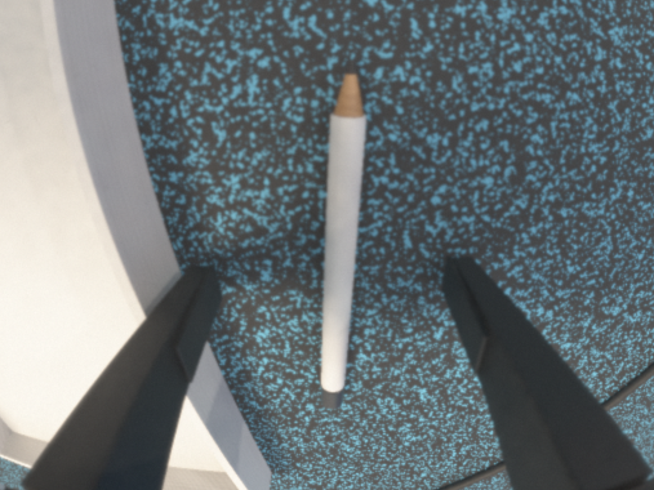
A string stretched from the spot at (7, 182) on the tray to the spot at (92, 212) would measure 6 centimetres.
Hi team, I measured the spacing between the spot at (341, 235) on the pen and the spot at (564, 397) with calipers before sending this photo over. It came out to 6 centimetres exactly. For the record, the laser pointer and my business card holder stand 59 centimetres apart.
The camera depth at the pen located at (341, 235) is 9 centimetres.
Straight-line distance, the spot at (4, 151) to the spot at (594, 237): 18 centimetres.
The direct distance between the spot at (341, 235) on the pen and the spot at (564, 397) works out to 6 centimetres.
